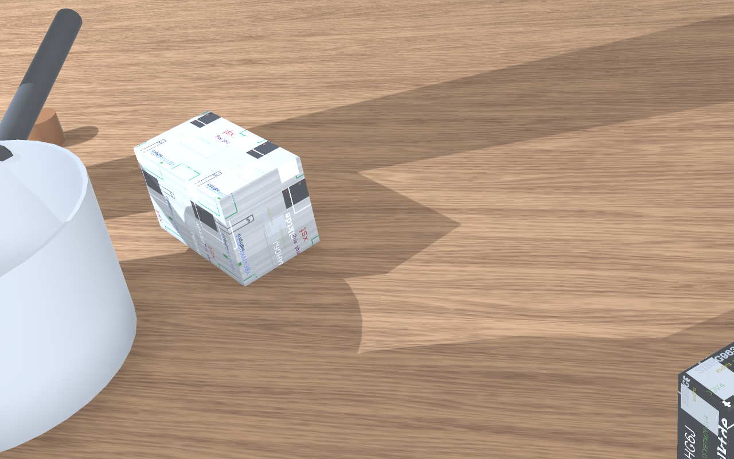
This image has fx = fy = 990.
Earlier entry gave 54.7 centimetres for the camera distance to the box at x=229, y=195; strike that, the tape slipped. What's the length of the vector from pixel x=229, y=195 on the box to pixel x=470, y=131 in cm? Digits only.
25.1
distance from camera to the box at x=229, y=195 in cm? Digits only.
66.9
